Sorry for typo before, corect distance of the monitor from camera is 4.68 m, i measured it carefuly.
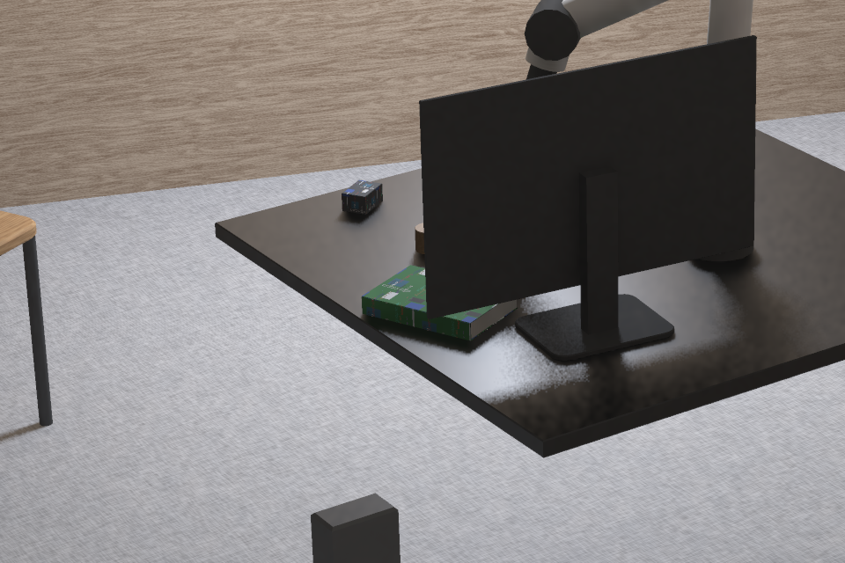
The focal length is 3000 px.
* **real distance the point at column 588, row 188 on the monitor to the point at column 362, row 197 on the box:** 0.7 m
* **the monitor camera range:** 4.68 m
